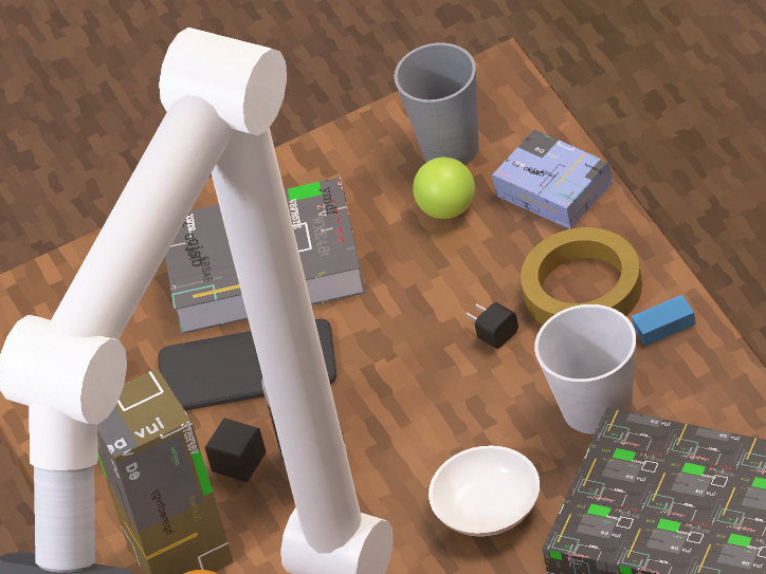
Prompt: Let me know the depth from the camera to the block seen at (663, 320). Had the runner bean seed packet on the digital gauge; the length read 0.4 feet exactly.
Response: 12.6 feet.

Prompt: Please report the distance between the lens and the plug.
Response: 12.7 feet.

